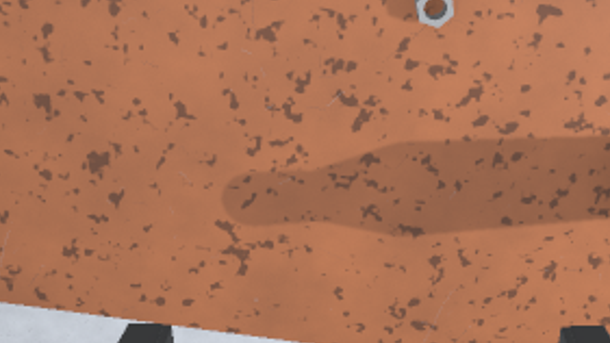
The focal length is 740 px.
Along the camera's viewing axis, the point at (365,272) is 49 centimeters out.
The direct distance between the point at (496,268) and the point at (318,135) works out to 15 centimeters.
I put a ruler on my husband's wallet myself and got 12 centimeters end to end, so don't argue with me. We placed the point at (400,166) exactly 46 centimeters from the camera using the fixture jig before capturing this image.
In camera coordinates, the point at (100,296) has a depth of 51 centimeters.
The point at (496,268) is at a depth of 50 centimeters.
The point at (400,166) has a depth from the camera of 46 centimeters.
